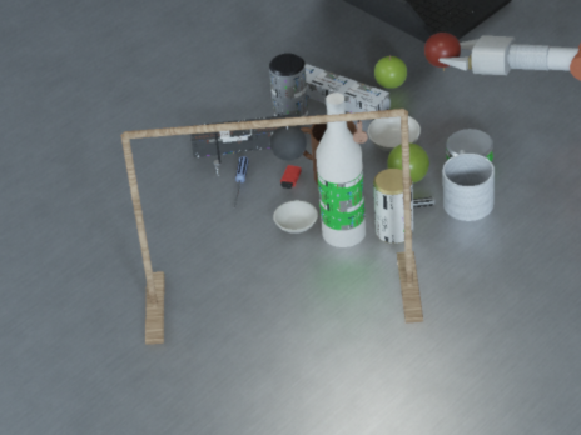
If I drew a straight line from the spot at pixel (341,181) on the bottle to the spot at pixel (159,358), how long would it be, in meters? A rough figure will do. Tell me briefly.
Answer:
Just about 0.4 m.
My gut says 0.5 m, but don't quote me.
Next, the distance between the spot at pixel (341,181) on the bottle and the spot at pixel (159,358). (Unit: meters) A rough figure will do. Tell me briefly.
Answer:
Close to 0.4 m.
